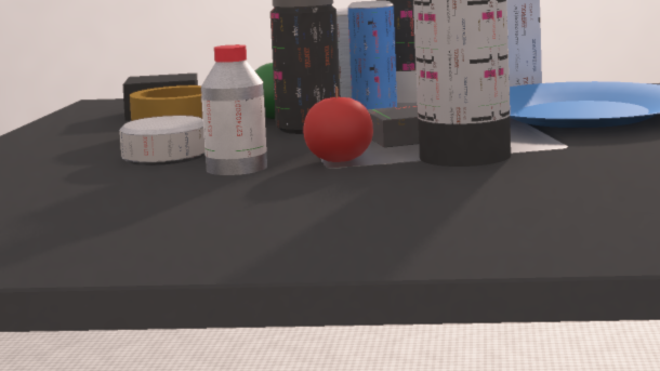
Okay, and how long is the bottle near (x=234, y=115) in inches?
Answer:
4.7
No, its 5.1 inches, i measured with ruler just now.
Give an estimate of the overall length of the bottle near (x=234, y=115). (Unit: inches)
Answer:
5.1
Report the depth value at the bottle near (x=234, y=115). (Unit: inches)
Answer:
43.7
